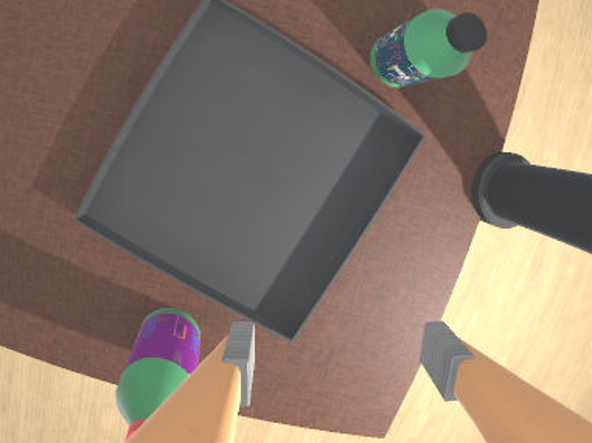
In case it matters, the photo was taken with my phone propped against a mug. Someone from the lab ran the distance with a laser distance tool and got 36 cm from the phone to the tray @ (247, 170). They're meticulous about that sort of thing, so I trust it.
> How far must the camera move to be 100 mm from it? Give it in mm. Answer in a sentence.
It works out to 260 mm.
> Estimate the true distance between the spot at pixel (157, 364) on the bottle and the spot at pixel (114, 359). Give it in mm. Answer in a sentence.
Measured point to point, the spot at pixel (157, 364) on the bottle and the spot at pixel (114, 359) are 131 mm apart.
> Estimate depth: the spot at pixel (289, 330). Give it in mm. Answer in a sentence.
Along the camera's viewing axis, the spot at pixel (289, 330) is 387 mm out.
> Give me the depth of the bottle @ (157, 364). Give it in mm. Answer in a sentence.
The range from the camera to the bottle @ (157, 364) is 276 mm.
